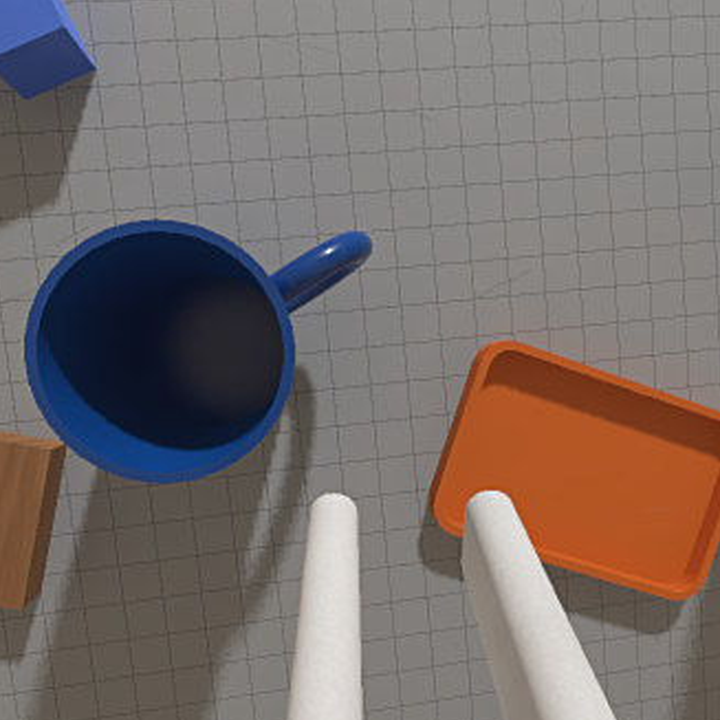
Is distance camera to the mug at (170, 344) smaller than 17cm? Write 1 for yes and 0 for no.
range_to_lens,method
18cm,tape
0
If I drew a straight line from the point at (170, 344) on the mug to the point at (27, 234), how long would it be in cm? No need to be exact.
6cm
